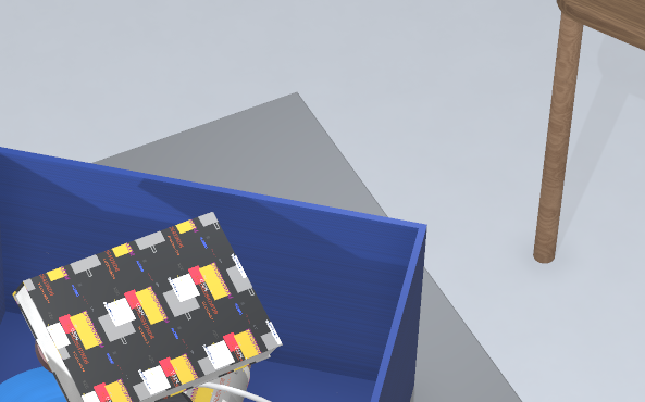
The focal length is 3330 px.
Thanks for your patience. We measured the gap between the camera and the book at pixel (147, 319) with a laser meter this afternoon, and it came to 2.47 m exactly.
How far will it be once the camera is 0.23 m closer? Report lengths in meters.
2.24
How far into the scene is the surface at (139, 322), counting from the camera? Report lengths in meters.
2.47
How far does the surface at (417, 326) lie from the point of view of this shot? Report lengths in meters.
2.61
